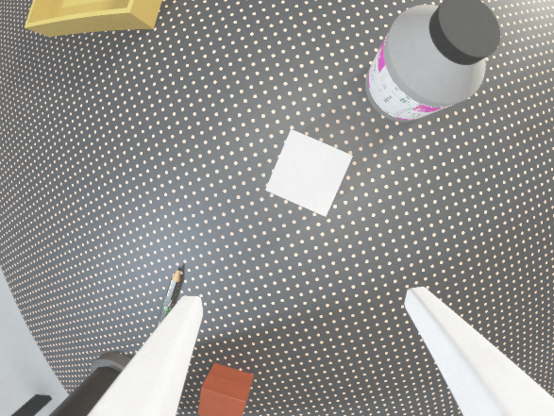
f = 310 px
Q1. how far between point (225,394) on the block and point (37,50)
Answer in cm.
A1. Approximately 43 cm

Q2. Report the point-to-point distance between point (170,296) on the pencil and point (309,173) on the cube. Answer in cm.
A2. Approximately 17.3 cm

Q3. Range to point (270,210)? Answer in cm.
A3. Approximately 24.8 cm

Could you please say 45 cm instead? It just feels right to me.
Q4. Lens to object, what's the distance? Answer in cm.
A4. Approximately 24.8 cm

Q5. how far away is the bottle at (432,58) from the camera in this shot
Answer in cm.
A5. Approximately 11.5 cm

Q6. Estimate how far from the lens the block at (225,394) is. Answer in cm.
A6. Approximately 24 cm

